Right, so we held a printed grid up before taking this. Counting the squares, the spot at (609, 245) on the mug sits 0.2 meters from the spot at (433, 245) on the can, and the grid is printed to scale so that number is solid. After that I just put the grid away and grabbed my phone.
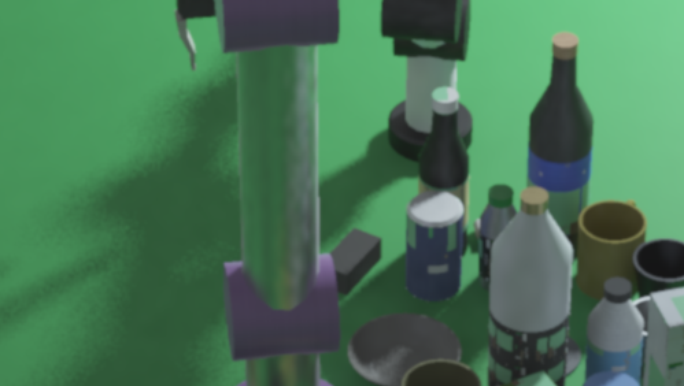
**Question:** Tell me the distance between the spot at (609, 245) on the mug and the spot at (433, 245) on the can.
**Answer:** Straight line: 0.2 meters.

